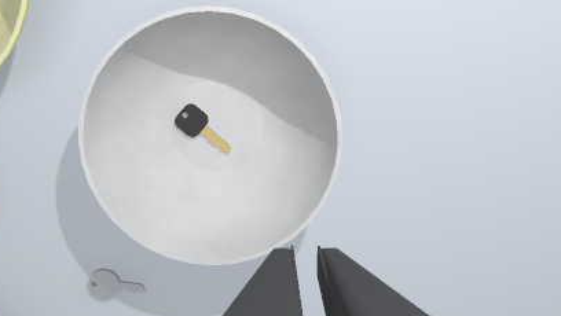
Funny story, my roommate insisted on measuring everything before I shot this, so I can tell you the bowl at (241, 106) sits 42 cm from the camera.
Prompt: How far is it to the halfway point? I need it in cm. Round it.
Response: That would be 21 cm.

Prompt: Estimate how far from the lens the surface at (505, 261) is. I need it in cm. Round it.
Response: That's 45 cm.

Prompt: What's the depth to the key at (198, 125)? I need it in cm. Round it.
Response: The depth is 42 cm.

